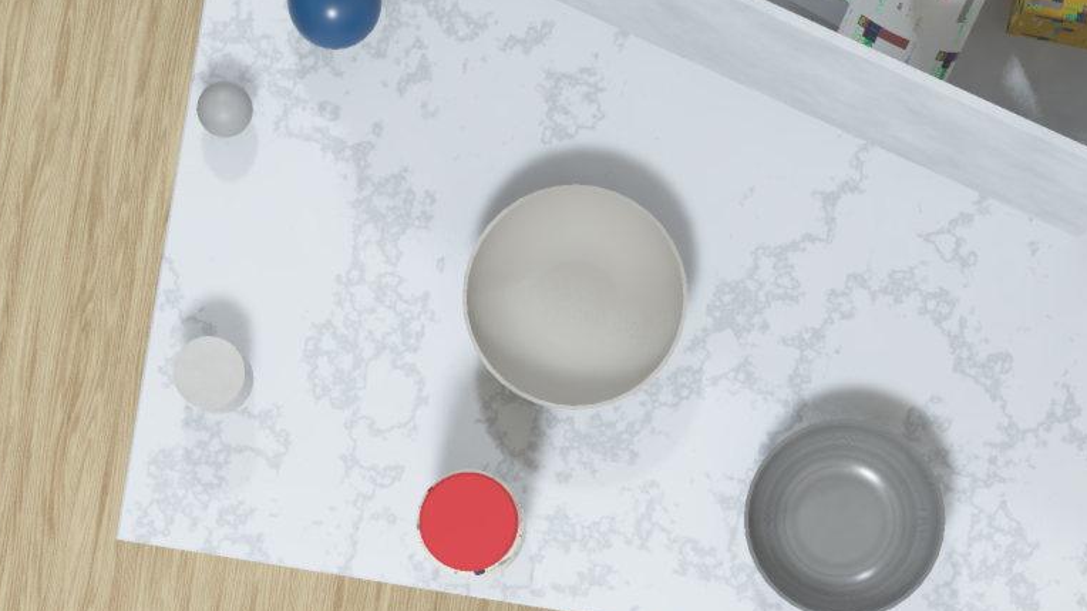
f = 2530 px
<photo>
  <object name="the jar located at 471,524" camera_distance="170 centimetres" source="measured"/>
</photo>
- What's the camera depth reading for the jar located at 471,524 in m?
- 1.7 meters
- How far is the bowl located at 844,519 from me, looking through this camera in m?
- about 1.84 meters
